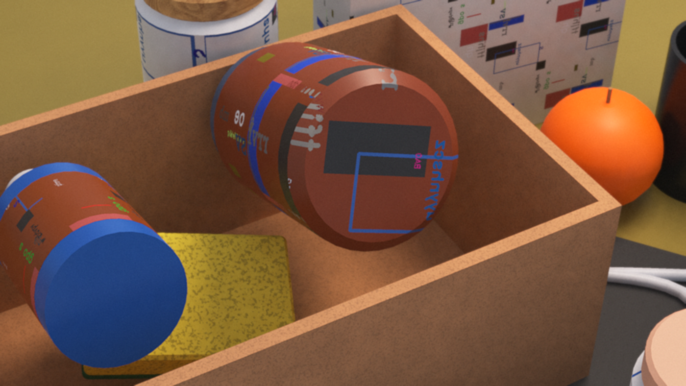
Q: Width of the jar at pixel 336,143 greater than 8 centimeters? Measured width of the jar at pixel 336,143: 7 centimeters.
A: no
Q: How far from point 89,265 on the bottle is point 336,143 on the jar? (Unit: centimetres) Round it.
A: 10 centimeters
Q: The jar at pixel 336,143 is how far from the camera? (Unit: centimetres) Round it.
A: 49 centimeters
